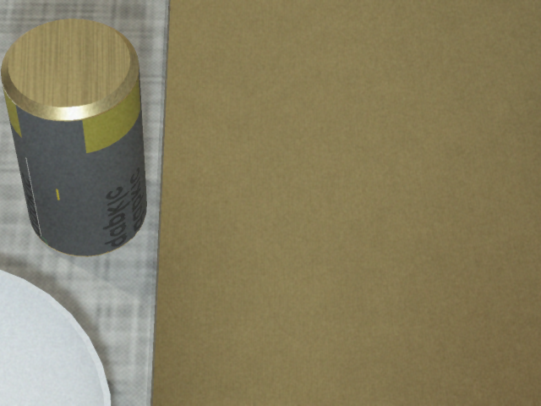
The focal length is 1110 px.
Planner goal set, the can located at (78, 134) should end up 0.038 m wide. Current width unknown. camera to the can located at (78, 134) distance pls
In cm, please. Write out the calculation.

Actual span ≈ 6.4 cm
Endpoints: (15, 150), (142, 125)
Span in the image = √((142 − 15)² + (150 − 125)²) = 129 px
Depth = focal length × actual span / span in the image = 1110 × 6.4 / 129 = 55.1 cm
